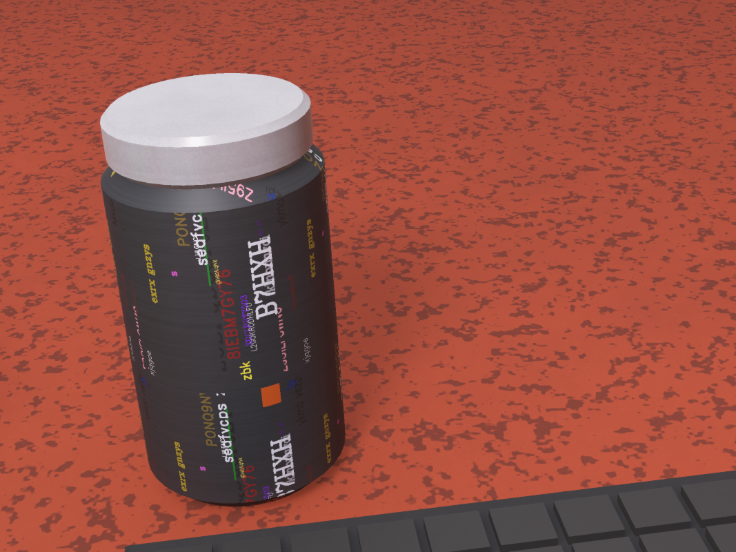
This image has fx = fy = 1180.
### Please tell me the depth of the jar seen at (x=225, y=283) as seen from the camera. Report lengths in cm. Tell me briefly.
Maybe 32.9 cm.

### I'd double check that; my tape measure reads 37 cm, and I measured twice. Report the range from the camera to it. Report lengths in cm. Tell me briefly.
37 cm from the camera.

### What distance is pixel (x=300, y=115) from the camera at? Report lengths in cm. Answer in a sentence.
The depth is 37.1 cm.

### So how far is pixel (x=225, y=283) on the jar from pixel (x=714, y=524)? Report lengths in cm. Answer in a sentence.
I get 17.1 cm.

